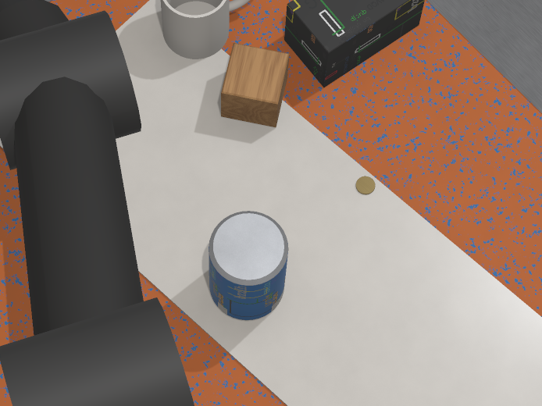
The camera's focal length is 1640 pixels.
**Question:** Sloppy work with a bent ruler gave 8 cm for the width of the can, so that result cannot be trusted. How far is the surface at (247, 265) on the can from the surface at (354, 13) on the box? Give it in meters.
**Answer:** 0.3 m

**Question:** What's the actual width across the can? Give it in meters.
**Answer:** 0.07 m

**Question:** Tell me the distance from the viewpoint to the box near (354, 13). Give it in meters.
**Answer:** 1.65 m

